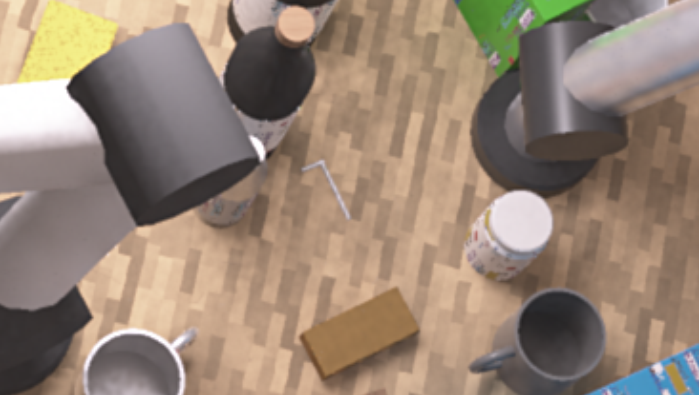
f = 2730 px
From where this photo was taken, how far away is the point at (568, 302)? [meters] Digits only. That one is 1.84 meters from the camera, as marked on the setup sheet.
1.84
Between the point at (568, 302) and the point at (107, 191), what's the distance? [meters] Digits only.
0.43
